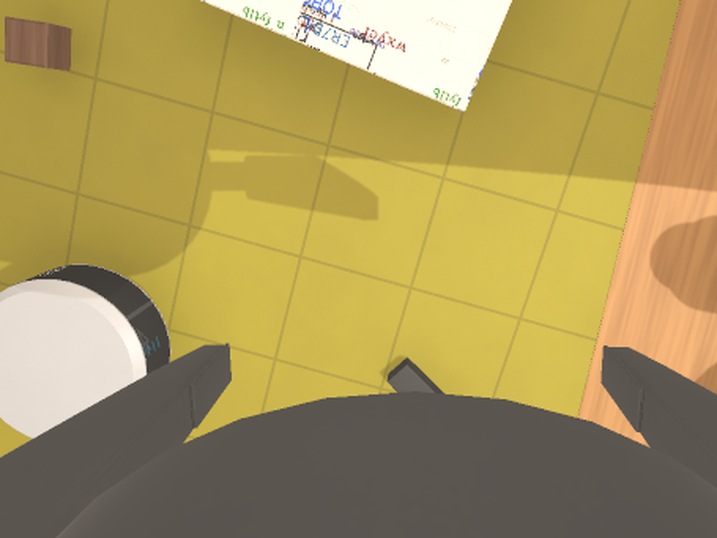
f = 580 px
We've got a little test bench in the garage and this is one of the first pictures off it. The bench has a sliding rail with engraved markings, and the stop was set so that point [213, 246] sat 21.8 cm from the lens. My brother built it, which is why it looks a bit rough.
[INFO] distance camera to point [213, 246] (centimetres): 21.8
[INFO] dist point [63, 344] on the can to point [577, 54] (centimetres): 19.9
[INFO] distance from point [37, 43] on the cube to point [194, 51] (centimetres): 4.8
